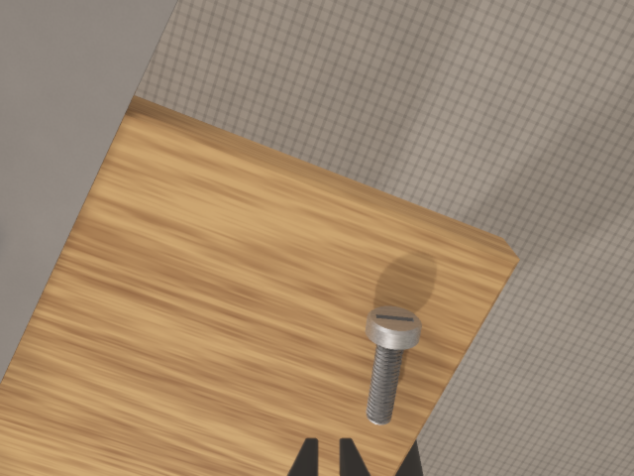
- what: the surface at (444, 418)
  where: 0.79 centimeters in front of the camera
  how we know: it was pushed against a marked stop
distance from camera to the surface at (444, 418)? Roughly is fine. About 104 centimeters, going by the photo. Is 0.79 centimeters a typo?
